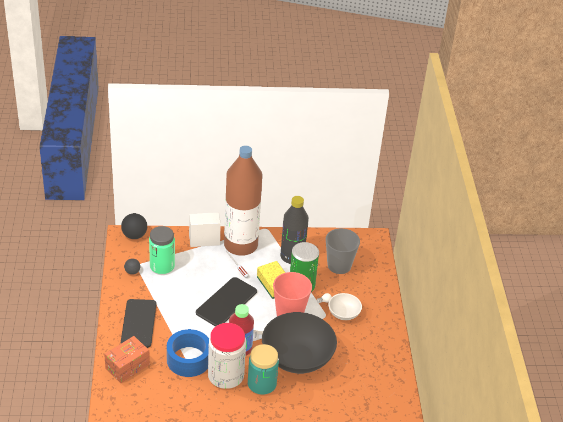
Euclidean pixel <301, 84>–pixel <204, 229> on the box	6ft
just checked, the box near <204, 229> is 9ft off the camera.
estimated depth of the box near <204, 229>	9ft
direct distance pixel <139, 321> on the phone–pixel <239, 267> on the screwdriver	1ft
